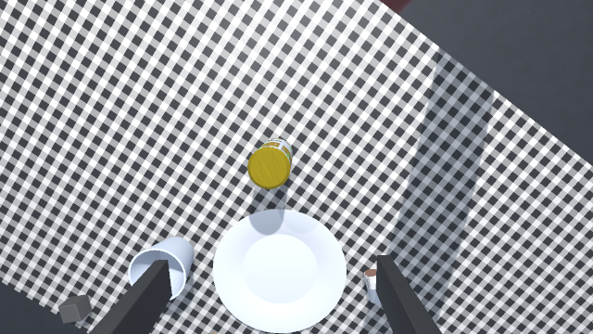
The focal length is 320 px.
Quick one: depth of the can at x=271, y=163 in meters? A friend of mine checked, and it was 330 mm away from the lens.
I'll go with the given 0.33m.
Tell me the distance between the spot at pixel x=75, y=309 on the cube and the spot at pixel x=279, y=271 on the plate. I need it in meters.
I get 0.3m.
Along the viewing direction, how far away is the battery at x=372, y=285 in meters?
0.454m from the camera.
